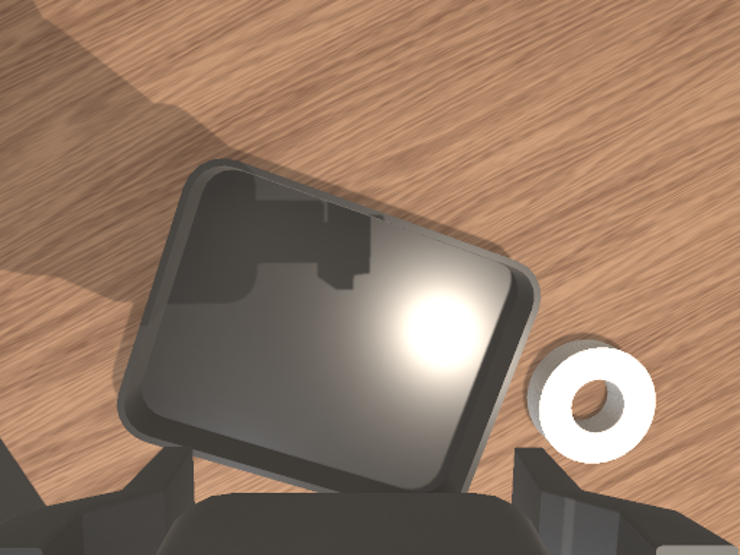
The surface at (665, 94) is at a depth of 12.1 in.
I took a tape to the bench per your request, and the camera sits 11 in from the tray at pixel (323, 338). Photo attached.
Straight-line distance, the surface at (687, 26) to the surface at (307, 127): 8.1 in.
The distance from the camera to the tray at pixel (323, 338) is 11 in.
